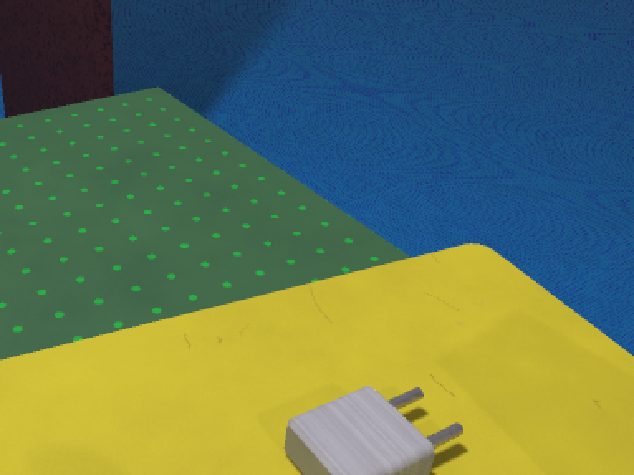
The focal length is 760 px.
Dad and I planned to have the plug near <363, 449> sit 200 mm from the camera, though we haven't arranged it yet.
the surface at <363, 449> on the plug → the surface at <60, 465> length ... 96 mm
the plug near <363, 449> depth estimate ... 240 mm
